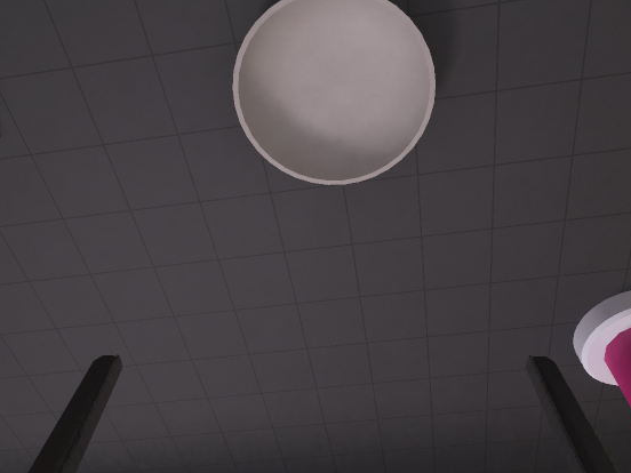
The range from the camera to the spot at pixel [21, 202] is 36.4 centimeters.
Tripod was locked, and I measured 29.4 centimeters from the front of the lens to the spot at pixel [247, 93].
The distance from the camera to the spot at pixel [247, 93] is 29.4 centimeters.
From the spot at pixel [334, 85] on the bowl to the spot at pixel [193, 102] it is 8.8 centimeters.
